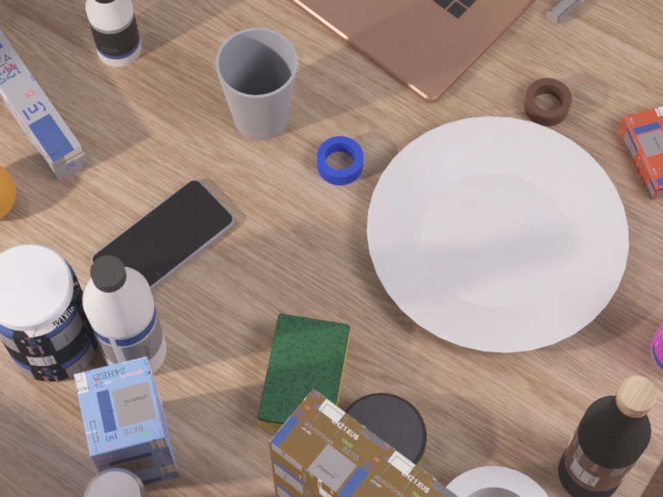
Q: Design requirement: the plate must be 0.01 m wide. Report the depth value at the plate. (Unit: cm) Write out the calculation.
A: Physical size ≈ 26.3 cm
Edges: (368, 226), (627, 242)
Size in the image = sqrt((627 - 368)^2 + (242 - 226)^2) = 259 px
Focal length ≈ 1400 px
Depth = focal length * physical size / size in the image = 1400 * 26.3 / 259 = 142.2 cm
